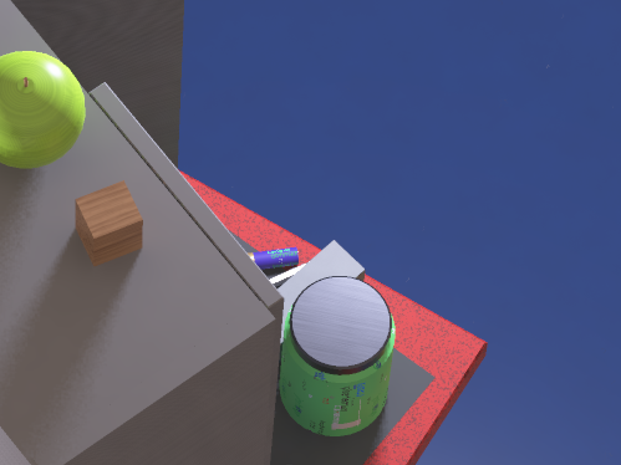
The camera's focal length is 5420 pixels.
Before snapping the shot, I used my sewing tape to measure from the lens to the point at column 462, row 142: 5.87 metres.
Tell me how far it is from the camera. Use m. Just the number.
5.87
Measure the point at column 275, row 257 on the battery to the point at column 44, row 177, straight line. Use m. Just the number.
0.76
